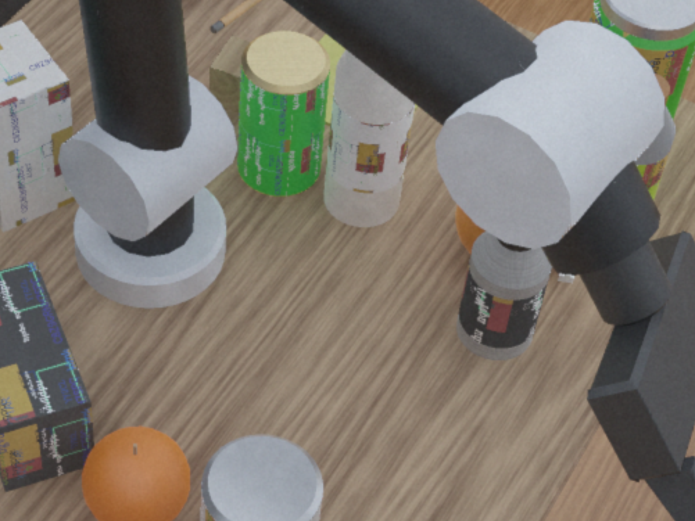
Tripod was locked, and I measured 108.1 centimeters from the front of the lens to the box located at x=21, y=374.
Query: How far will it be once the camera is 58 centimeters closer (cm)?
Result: 50.1 centimeters.
